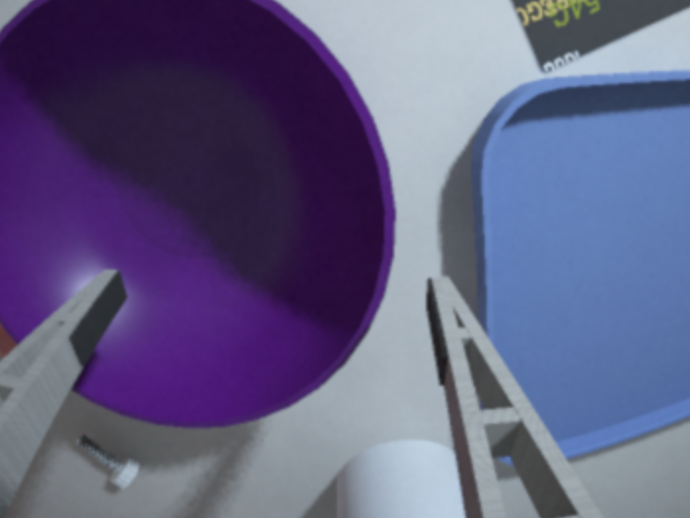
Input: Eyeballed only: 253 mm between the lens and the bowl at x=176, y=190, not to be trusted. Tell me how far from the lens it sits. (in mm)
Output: 176 millimetres
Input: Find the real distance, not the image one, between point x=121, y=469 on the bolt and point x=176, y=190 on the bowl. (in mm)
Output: 160 millimetres
